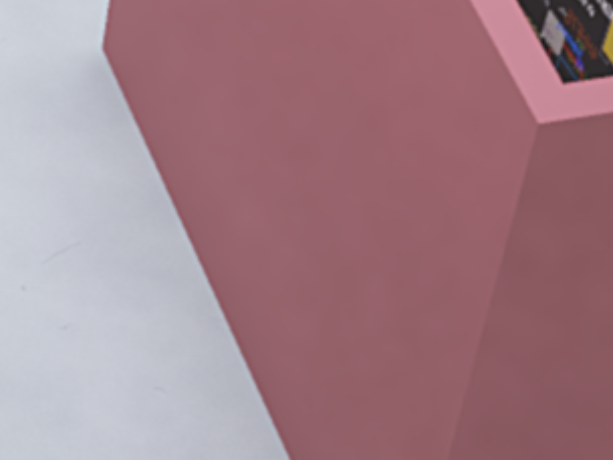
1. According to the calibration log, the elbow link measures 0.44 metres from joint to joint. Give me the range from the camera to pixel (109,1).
1.173 metres or so.
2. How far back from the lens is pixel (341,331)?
Roughly 1.021 metres from the viewpoint.
